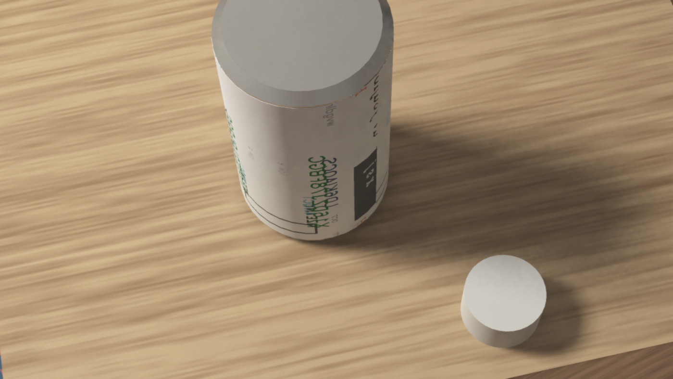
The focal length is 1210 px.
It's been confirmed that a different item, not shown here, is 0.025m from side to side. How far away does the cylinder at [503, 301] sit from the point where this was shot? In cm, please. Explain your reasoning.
Real span: about 3.3 cm
Edges: (463, 291), (542, 311)
Span in pixels = sqrt((542 - 463)^2 + (311 - 291)^2) = 81 px
Depth = focal length * real span / span in pixels = 1210 * 3.3 / 81 = 49.3 cm
